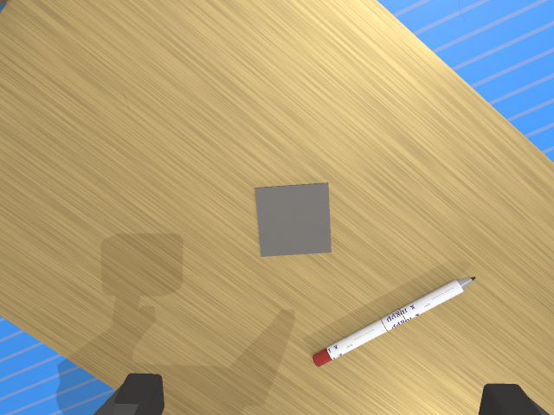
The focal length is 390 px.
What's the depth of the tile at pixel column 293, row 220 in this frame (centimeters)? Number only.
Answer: 25.8
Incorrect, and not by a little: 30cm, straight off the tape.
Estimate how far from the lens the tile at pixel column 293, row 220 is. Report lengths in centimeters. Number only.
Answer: 30
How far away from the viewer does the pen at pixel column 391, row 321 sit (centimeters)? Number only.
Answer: 31.2
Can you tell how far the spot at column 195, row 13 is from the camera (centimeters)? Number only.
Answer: 26.7
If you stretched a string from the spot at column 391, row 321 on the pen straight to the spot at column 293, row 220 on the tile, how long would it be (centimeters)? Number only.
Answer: 11.3
